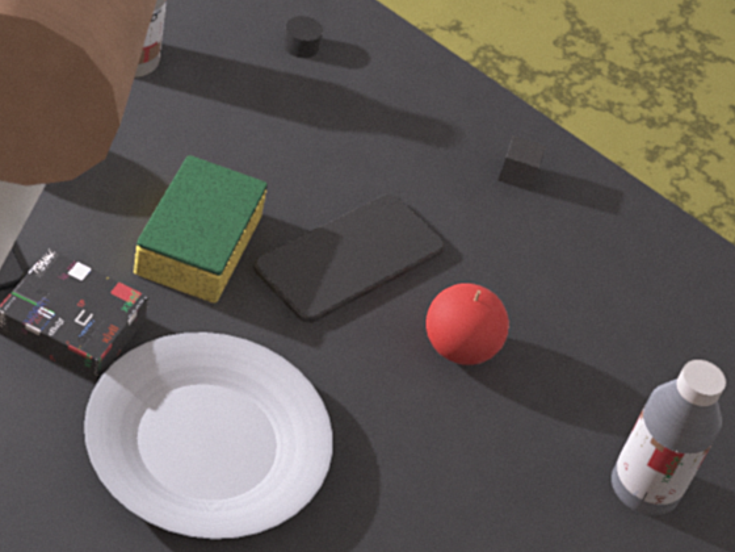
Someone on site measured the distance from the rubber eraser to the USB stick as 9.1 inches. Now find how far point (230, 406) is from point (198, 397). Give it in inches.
About 1 inch.
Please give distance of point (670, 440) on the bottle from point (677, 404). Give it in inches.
About 1.1 inches.
